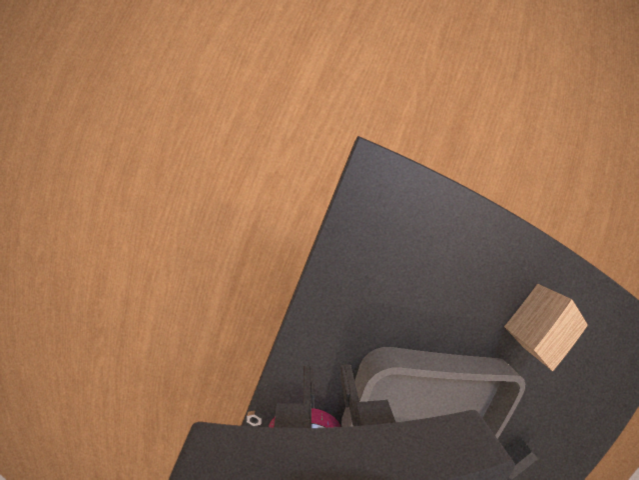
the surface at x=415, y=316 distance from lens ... 11 inches.
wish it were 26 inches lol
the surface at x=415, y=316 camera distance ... 11 inches.
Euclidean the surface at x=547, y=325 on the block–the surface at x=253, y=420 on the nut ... 13 inches.
